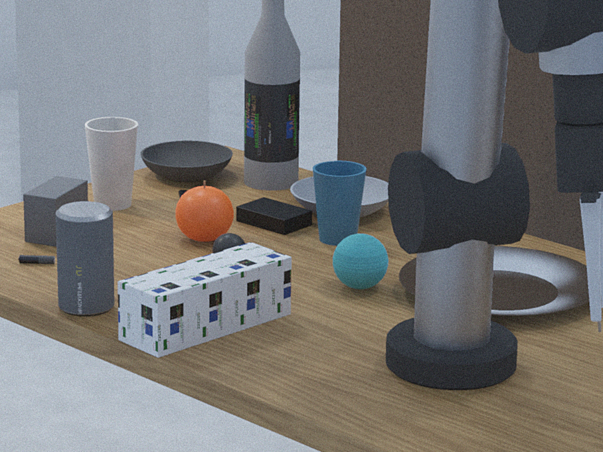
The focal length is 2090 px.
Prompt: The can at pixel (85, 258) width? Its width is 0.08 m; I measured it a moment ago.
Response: 0.08 m

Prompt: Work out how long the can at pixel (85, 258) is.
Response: 0.17 m

